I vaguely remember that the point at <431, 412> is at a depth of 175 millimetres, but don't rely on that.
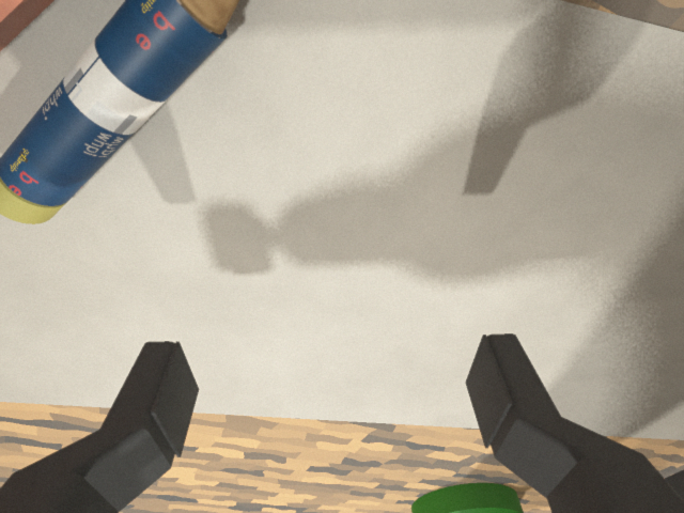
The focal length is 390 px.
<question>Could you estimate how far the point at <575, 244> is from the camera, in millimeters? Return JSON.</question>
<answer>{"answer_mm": 152}</answer>
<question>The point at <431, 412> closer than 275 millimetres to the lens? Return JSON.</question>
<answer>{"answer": true}</answer>
